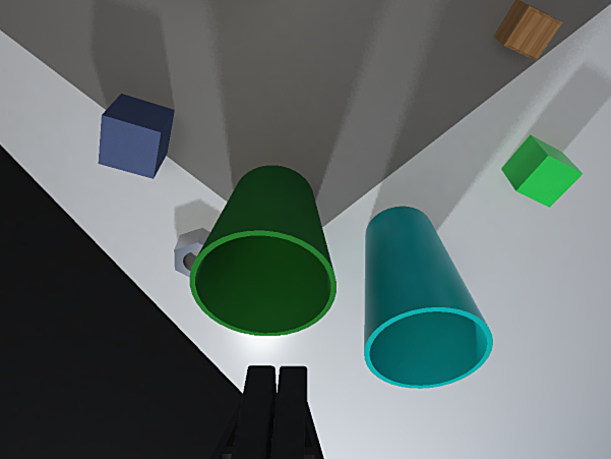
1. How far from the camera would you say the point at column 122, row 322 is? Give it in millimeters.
798
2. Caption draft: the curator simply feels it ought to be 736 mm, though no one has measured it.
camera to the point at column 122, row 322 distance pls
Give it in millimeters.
798
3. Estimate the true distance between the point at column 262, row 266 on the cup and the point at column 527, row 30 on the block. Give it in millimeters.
198
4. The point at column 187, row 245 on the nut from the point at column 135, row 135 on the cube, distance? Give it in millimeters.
90
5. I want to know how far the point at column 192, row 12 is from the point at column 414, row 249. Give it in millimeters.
177
